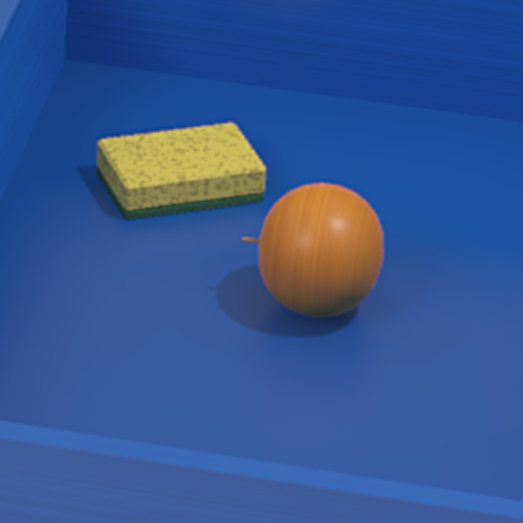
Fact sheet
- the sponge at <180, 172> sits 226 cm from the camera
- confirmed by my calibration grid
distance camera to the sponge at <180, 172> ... 226 cm
